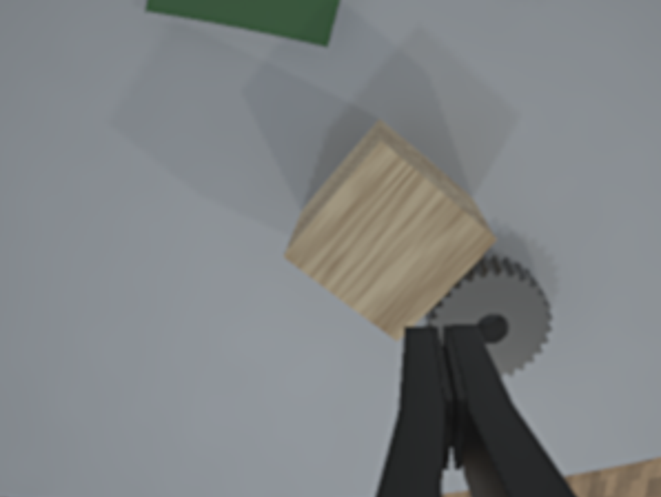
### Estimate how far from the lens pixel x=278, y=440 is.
25.2 centimetres

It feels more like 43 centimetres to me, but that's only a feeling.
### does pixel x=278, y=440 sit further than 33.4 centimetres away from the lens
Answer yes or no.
No

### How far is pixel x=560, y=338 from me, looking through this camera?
22.4 centimetres

